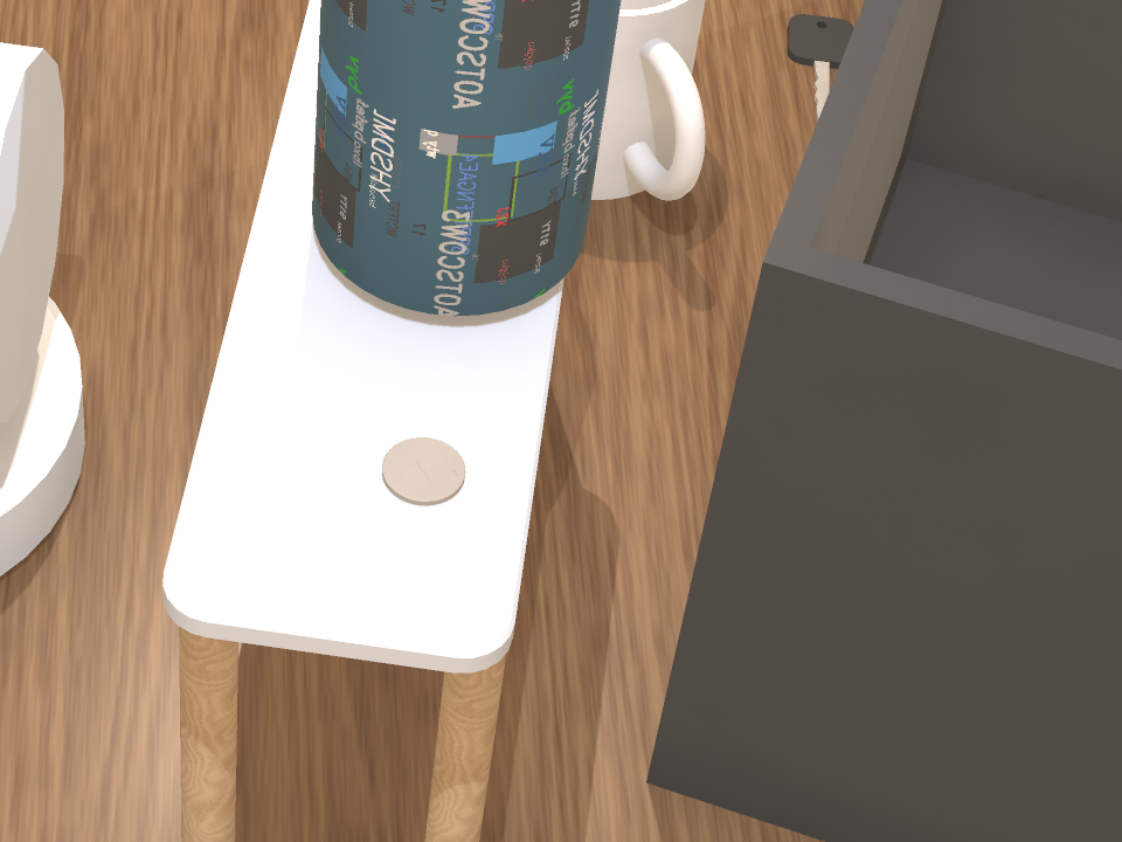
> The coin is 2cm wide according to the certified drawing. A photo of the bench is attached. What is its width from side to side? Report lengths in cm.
2
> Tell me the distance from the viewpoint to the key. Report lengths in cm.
100.7
